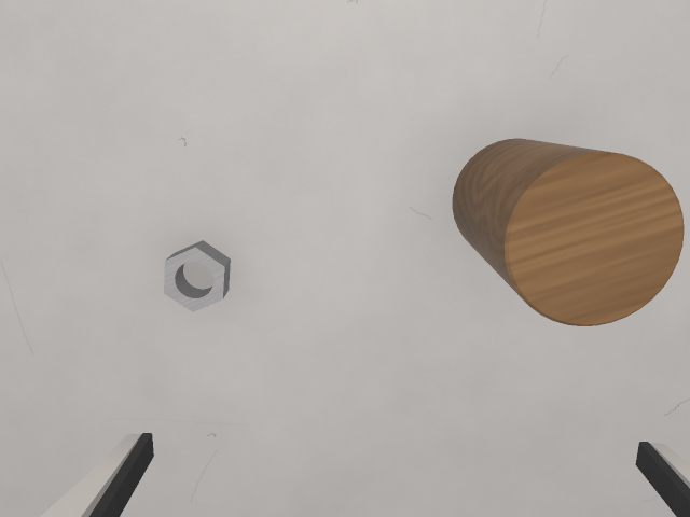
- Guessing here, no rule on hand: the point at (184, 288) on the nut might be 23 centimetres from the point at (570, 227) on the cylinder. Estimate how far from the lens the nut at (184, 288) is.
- 25.4 centimetres
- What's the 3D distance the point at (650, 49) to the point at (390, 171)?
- 11.8 centimetres
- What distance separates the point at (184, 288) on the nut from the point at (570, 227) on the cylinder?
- 16.4 centimetres
